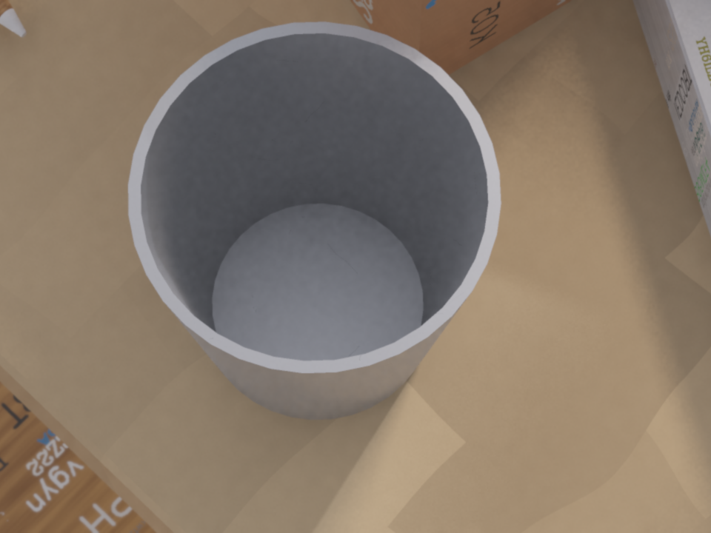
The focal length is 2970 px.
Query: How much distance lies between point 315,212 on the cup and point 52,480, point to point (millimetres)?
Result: 909 mm
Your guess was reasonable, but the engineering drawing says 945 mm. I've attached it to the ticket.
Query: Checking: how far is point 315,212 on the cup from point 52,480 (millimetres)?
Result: 945 mm
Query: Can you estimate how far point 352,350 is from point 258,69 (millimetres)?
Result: 96 mm
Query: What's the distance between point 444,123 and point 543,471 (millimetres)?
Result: 111 mm
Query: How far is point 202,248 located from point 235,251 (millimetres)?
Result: 23 mm
